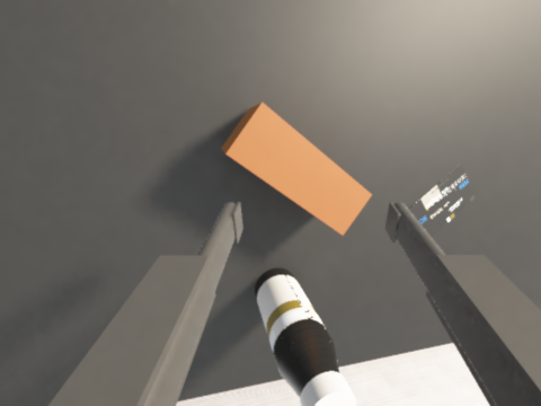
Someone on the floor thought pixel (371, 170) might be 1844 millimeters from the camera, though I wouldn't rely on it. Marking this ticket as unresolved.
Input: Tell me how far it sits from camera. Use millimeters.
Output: 265 millimeters
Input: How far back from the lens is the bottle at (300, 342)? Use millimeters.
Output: 175 millimeters
